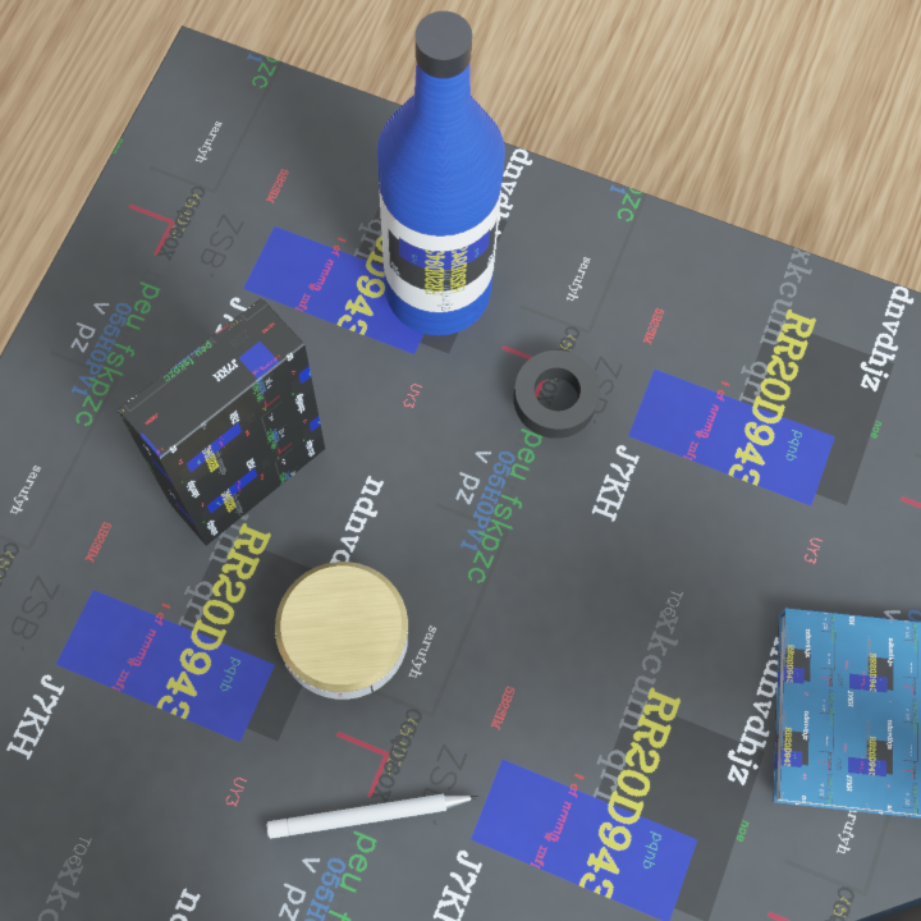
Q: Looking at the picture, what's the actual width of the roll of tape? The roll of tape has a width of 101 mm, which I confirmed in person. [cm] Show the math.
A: Actual size = 10.1 cm, as given
So the width is 10.1 cm.
